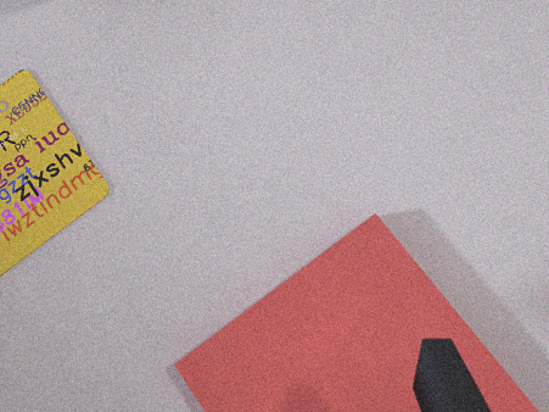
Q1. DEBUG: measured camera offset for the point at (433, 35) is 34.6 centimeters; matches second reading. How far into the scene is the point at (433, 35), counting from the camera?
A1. 34.6 centimeters

